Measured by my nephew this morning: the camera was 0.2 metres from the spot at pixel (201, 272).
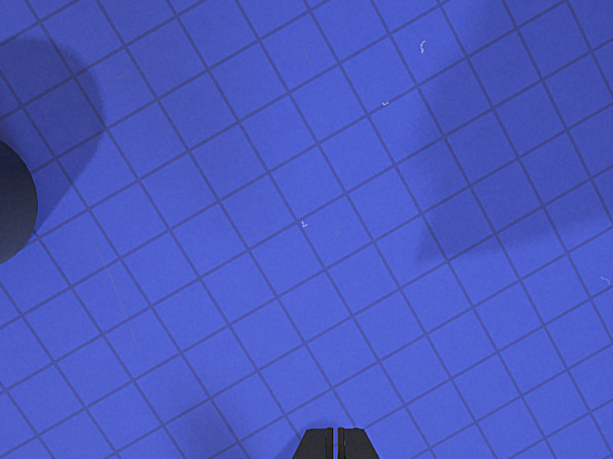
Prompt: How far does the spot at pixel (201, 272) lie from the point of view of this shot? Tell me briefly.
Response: 0.2 metres.

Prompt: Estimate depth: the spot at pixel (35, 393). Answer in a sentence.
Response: It's 0.204 metres away.

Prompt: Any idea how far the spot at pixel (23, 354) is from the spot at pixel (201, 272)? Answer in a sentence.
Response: It comes to 0.075 metres.

